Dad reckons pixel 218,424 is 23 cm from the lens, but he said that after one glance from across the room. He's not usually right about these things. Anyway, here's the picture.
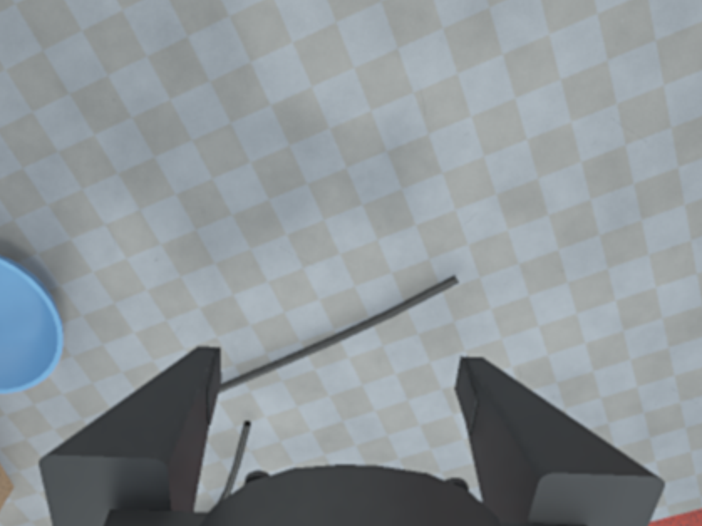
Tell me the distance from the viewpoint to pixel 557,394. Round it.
about 40 cm

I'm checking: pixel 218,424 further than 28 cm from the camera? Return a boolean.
true

